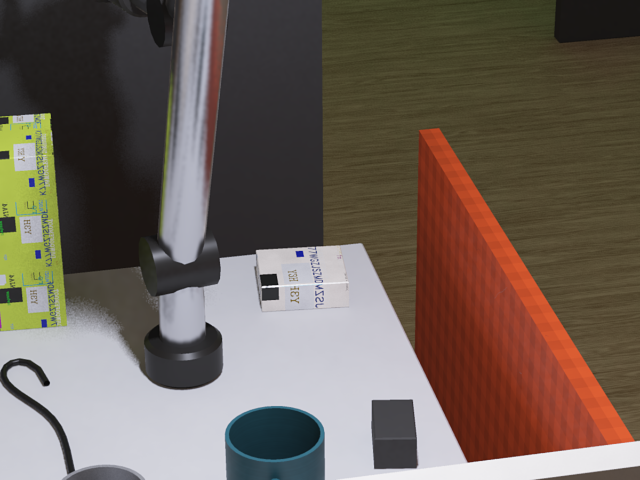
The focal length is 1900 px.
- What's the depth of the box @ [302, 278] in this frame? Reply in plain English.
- Along the camera's viewing axis, the box @ [302, 278] is 175.1cm out.
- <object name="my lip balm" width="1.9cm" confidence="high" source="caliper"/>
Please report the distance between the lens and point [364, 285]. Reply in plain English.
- The camera is separated from point [364, 285] by 179.4cm.
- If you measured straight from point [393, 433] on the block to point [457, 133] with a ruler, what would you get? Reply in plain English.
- From point [393, 433] on the block to point [457, 133] it is 237.6cm.
